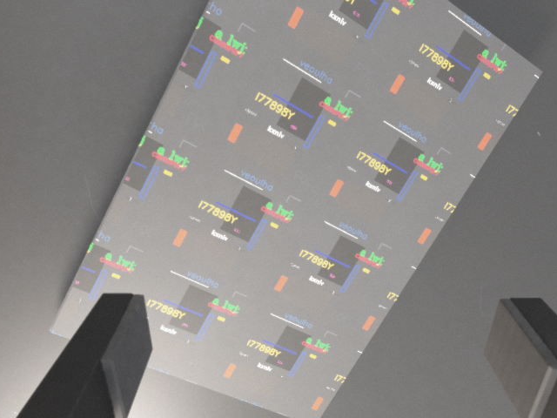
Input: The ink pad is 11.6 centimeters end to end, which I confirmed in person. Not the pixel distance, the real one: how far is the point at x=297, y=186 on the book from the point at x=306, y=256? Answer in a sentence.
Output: The 3D distance between the point at x=297, y=186 on the book and the point at x=306, y=256 comes to 3.5 centimeters.
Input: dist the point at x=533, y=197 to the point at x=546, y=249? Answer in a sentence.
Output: Measured in 3D, the distance from the point at x=533, y=197 to the point at x=546, y=249 is 3.4 centimeters.
